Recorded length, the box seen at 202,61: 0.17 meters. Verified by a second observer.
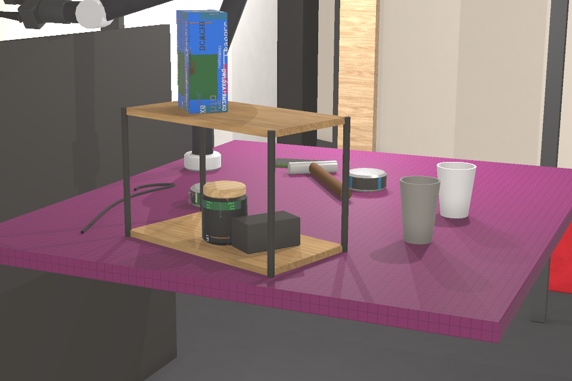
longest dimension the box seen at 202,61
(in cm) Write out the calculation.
Real span = 17.0 cm, as given
There's nothing to calculate: the length is 17.0 cm.
